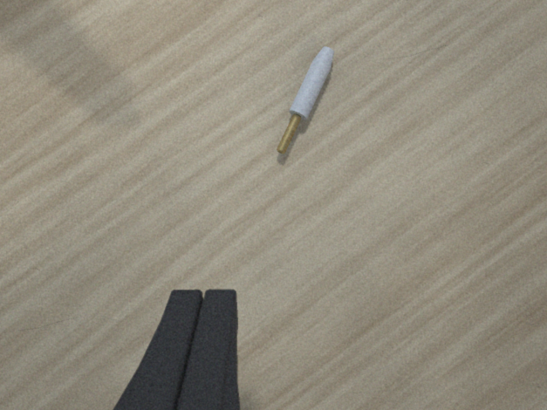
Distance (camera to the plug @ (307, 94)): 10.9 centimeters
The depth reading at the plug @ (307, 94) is 10.9 centimeters.
